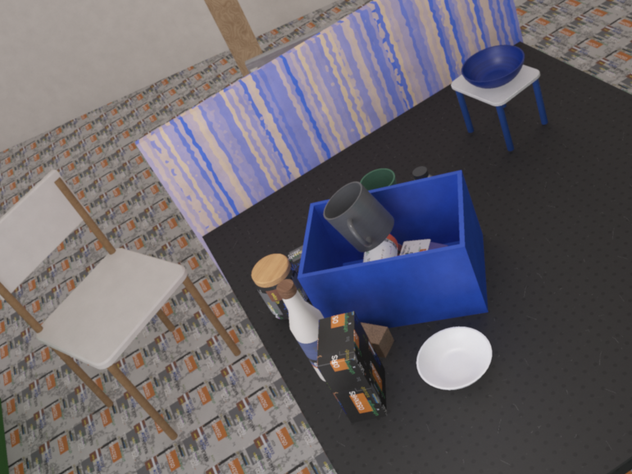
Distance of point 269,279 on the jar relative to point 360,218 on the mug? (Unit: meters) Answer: That's roughly 0.229 m.
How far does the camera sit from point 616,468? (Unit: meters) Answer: About 1.076 m from the camera.
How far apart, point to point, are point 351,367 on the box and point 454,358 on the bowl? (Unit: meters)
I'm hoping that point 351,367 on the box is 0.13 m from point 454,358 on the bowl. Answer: About 0.214 m apart.
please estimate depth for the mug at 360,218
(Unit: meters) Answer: It's roughly 1.361 m from the lens.
